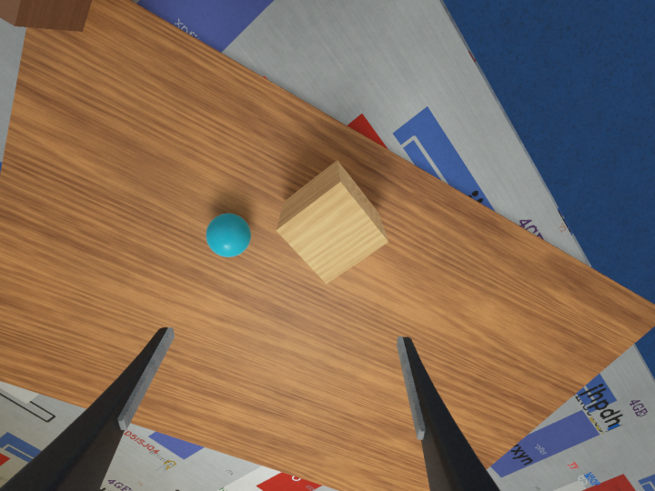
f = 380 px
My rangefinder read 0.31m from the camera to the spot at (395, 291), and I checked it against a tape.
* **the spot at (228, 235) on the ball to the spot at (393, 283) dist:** 0.135m
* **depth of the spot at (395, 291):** 0.31m
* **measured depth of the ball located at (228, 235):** 0.253m
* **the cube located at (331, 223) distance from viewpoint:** 0.229m
